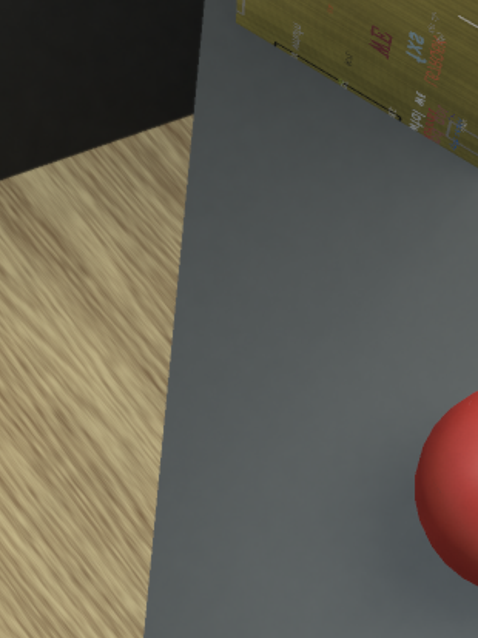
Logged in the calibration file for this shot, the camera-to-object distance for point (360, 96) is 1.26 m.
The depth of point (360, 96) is 1.26 m.
